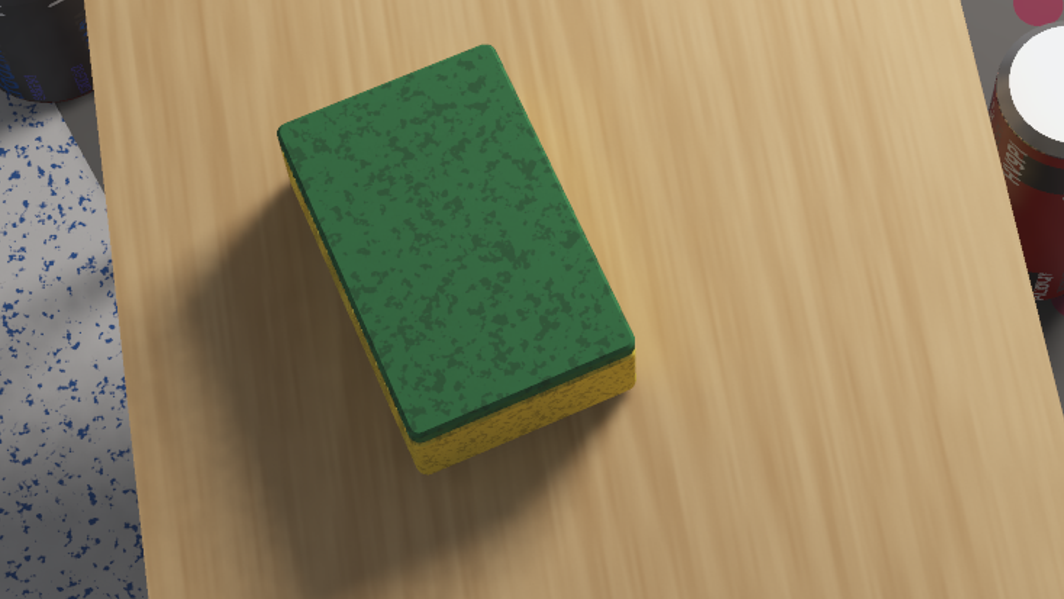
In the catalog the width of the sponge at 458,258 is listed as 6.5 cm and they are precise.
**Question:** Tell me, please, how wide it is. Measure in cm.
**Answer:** 6.5cm.

